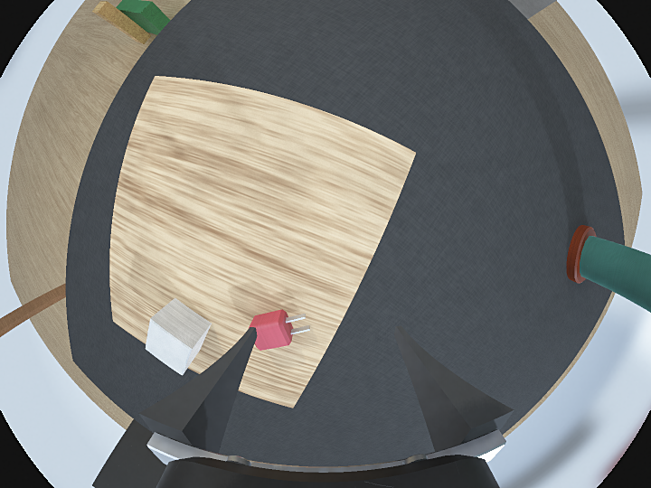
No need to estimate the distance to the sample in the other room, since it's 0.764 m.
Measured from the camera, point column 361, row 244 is 0.185 m away.
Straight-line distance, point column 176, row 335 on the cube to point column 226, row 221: 0.11 m.
